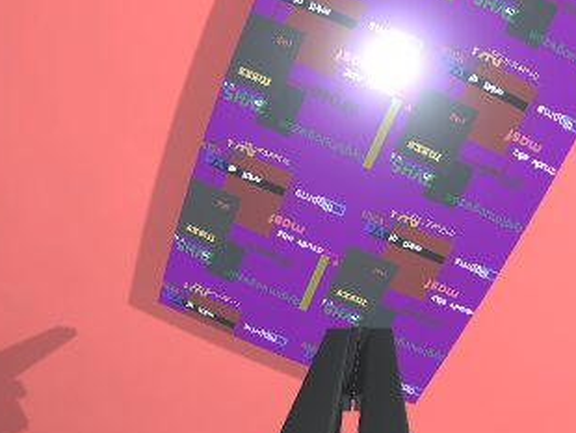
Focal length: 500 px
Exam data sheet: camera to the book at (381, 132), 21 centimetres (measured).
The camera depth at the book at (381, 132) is 21 centimetres.
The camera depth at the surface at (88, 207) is 29 centimetres.
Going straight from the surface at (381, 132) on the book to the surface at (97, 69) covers 16 centimetres.
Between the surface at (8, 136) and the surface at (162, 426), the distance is 23 centimetres.
